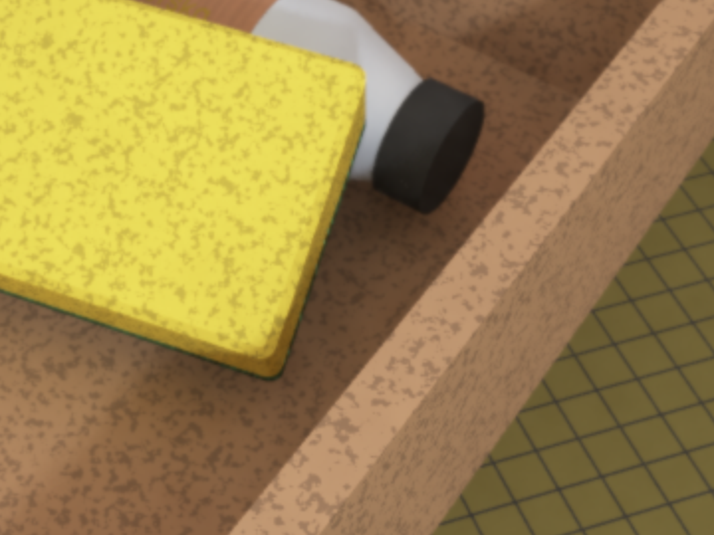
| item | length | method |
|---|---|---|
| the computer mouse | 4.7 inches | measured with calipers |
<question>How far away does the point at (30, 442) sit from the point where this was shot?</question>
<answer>approx. 12.8 inches</answer>
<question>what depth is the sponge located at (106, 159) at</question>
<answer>approx. 12.4 inches</answer>
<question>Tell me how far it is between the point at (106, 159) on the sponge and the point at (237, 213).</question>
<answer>approx. 1.2 inches</answer>
